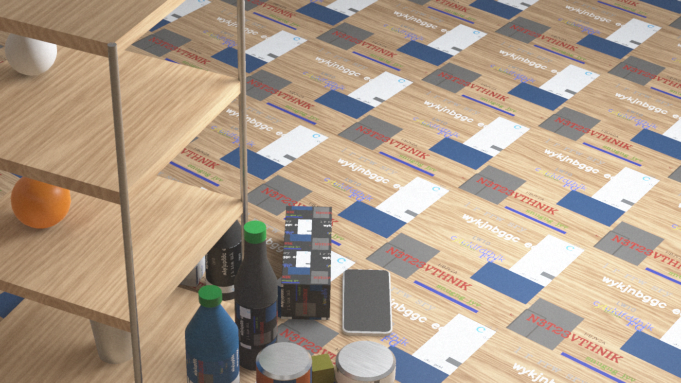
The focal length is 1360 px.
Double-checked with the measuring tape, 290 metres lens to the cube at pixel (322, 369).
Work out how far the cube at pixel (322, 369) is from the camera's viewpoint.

I think there's been a mix-up: it looks like 1.89 metres, not 290 metres.

